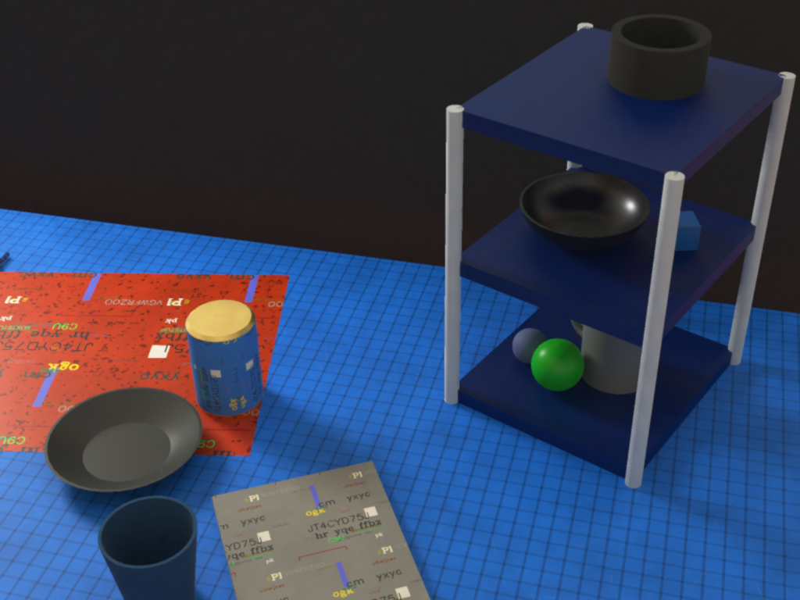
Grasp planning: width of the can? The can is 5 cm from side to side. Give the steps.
Physical size: about 5.0 cm (your figure)
No estimate is needed, so the answer is 5.0 cm.
